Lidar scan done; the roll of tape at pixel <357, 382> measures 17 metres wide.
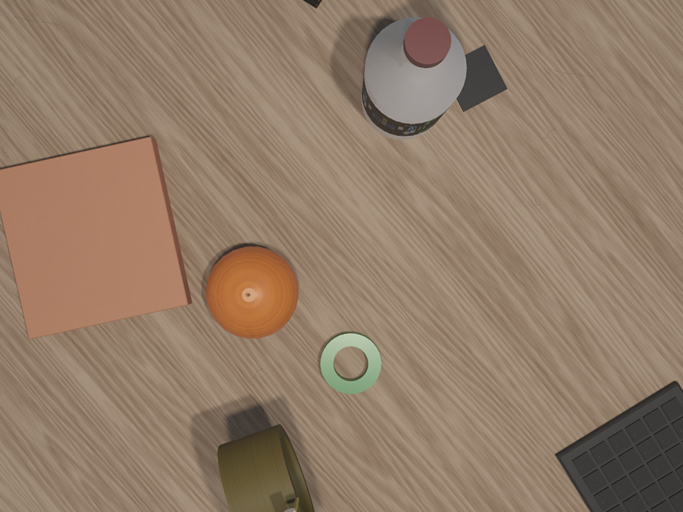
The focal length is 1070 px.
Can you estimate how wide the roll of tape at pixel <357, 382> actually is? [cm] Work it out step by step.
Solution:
17 metres can't be right, so I'll go by the picture.
Distance from the camera ≈ 97.3 cm
Opposite edges: (320, 362), (381, 362)
Apparent size = 381 − 320 = 61 px
Actual size = distance from the camera × apparent size ÷ focal length = 97.3 × 61 ÷ 1070 = 5.5 cm
